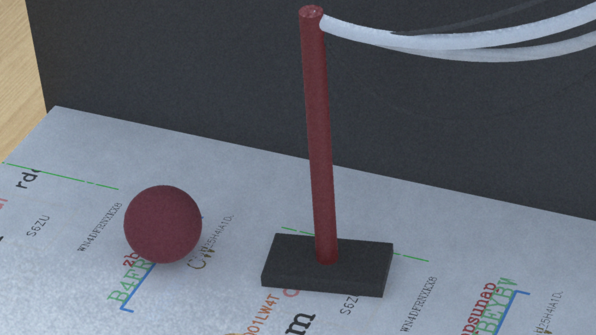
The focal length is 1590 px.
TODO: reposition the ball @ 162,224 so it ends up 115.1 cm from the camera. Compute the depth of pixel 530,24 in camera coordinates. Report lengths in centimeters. Relative to the camera, pixel 530,24 sits at a depth of 115.4 cm.
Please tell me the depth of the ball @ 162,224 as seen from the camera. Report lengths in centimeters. Measured from the camera, the ball @ 162,224 is 132.1 cm away.
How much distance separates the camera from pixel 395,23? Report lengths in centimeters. Seen from the camera, pixel 395,23 lies at a depth of 133.7 cm.
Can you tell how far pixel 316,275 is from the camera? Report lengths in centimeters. Along the camera's viewing axis, pixel 316,275 is 131.8 cm out.
